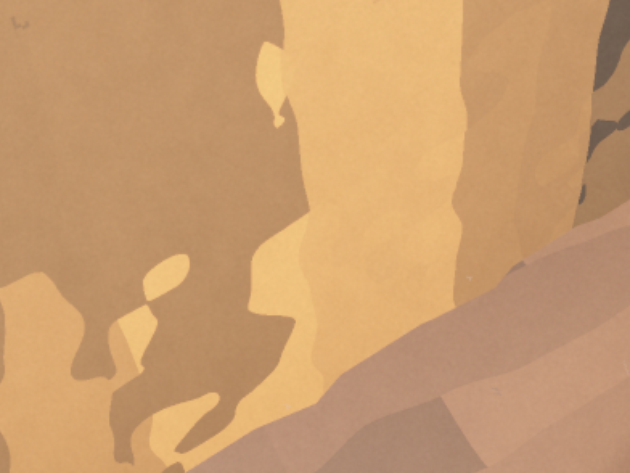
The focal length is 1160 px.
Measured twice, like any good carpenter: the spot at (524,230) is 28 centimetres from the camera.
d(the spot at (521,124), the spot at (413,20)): 5 centimetres
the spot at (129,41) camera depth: 17 centimetres
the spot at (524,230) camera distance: 28 centimetres
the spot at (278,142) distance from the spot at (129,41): 4 centimetres
